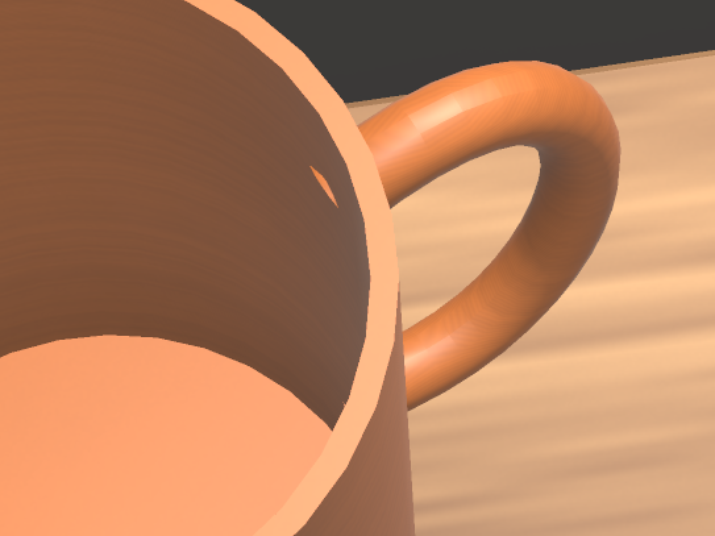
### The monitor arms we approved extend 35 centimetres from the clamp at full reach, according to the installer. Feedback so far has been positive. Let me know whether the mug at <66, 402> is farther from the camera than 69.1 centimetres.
No.

